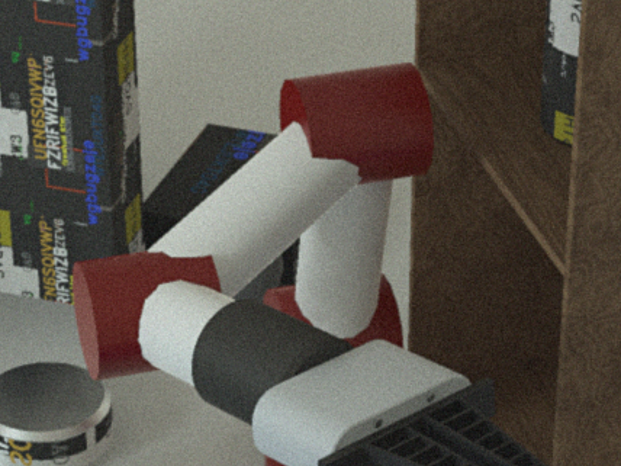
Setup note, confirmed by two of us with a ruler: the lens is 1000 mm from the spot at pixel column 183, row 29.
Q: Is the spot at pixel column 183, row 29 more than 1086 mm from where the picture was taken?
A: no
